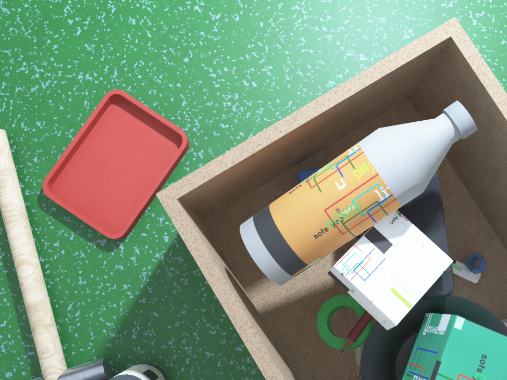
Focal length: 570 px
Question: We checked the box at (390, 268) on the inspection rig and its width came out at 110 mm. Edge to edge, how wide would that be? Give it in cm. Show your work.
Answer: Real size = 11.0 cm (as stated)
No estimate is needed, so the answer is 11.0 cm.
